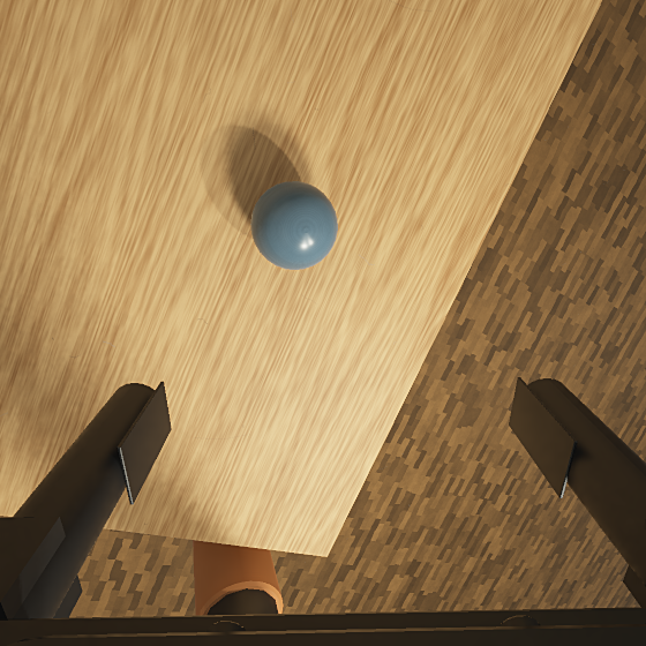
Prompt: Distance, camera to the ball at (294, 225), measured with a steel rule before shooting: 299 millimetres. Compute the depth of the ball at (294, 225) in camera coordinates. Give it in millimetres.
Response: Seen from the camera, the ball at (294, 225) lies at a depth of 299 millimetres.

